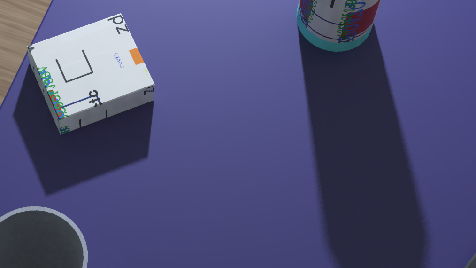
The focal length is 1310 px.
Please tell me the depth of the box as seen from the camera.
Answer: Around 103.8 centimeters
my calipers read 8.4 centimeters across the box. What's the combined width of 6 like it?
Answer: 50.4 centimeters
